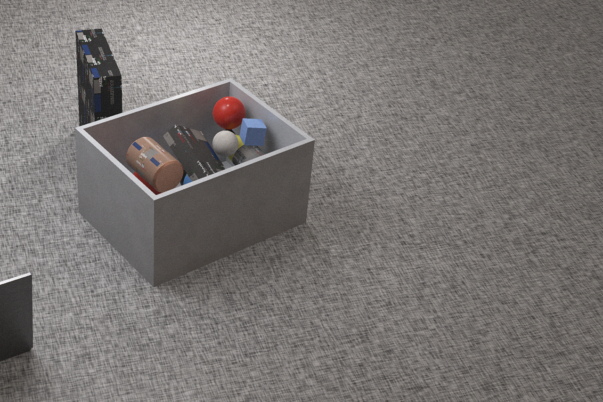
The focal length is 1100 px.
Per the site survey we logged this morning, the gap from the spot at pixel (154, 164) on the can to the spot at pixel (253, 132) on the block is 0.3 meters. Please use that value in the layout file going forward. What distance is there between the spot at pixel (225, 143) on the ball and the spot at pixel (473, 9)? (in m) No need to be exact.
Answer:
1.5 meters
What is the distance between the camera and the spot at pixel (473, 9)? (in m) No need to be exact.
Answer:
3.8 meters
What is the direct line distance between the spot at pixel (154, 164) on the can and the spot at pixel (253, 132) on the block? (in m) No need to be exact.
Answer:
0.3 meters
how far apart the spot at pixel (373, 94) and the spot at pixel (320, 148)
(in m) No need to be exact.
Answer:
0.4 meters
